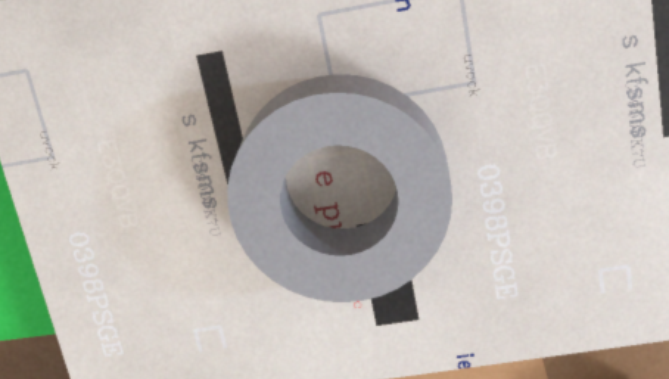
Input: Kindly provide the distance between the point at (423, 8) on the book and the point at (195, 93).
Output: About 0.068 meters apart.
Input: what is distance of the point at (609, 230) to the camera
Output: 0.298 meters or so.
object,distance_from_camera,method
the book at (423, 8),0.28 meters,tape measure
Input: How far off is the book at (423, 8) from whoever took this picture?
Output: That's given as 0.28 meters.
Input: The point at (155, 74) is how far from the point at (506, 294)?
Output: I get 0.122 meters.
